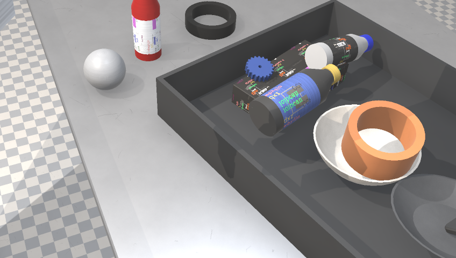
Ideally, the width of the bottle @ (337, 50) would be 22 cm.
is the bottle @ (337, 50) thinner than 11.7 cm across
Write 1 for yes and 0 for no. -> 1
